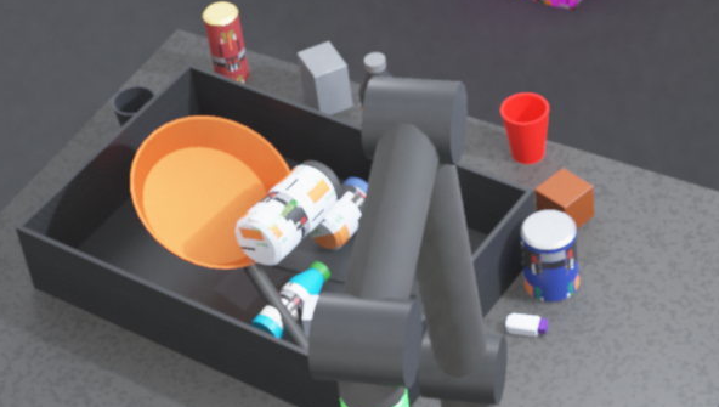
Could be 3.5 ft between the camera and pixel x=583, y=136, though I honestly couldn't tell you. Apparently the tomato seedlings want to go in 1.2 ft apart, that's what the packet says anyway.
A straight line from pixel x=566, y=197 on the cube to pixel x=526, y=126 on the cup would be 0.5 ft long.
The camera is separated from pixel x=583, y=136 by 13 ft.
